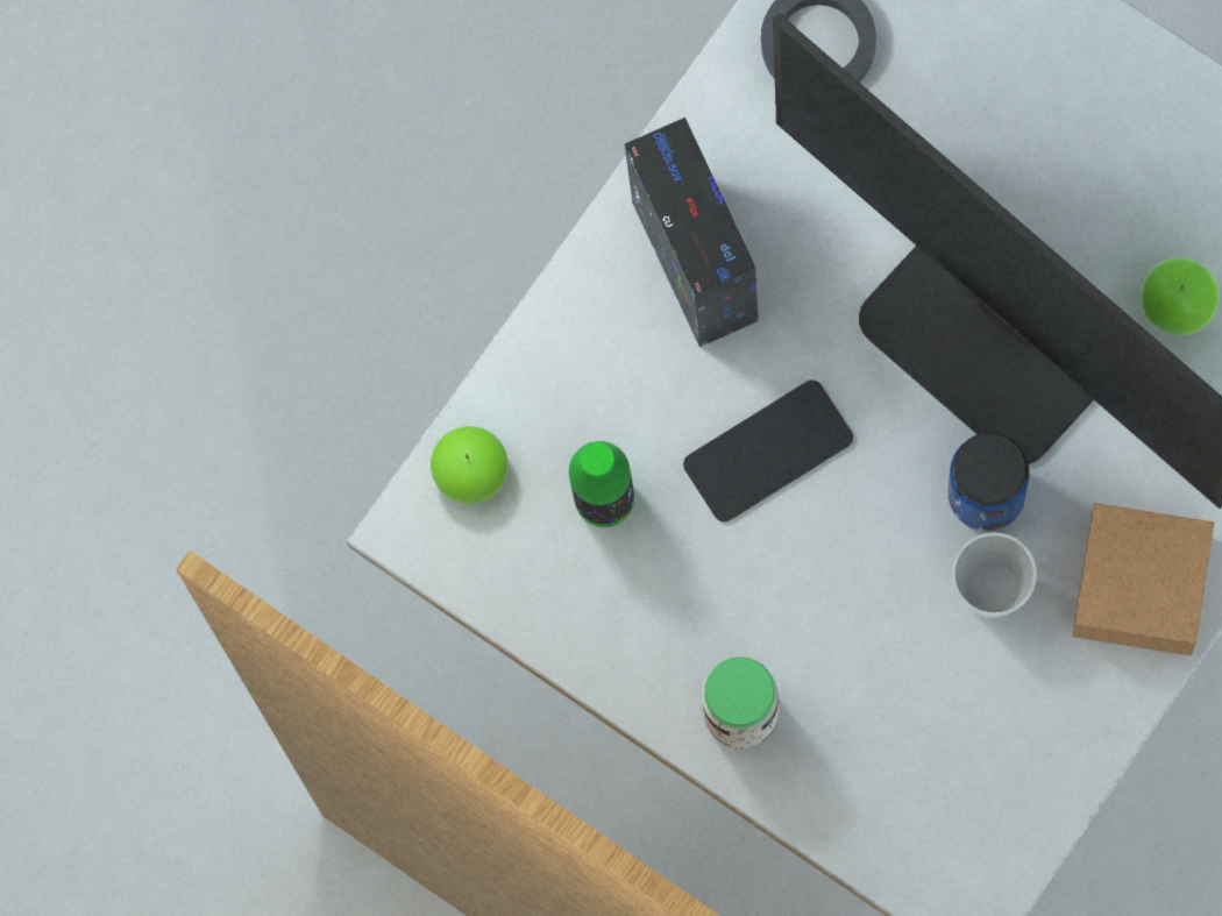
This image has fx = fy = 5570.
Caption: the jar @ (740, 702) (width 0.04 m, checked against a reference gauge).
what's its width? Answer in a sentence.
It's 0.04 m, as stated.
